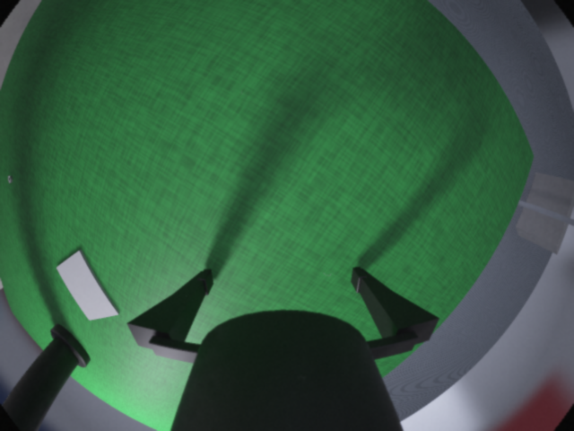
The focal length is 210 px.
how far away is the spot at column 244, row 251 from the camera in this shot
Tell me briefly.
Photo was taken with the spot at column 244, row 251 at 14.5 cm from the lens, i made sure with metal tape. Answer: It's 14.5 cm away.
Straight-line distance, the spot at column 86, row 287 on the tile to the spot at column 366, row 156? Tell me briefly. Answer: 29.4 cm
